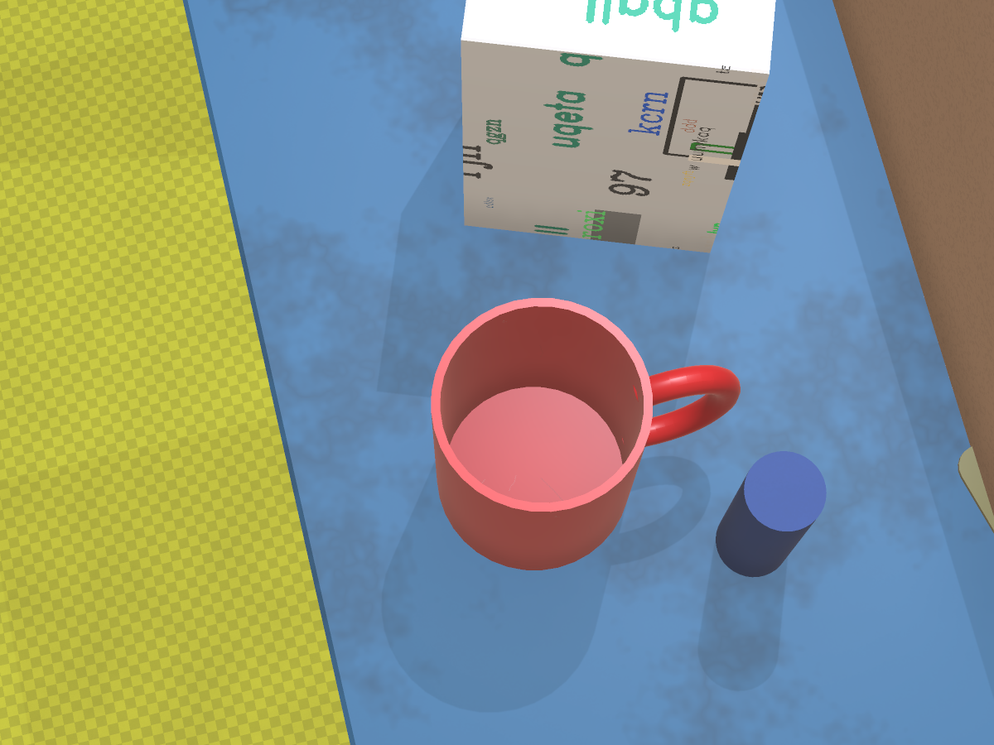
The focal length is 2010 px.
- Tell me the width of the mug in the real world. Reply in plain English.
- roughly 7.7 cm
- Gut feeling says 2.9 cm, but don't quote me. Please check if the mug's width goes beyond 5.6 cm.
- yes
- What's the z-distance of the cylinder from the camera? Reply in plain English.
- About 66.5 cm.
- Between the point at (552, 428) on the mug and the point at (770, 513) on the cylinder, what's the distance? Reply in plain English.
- approx 11.6 cm
